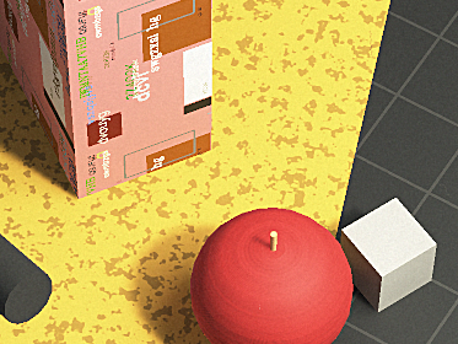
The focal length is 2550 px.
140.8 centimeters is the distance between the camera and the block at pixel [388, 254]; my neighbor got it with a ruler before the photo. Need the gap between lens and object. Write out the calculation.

Depth = 140.8 cm (from the question)
Answer: 140.8 cm
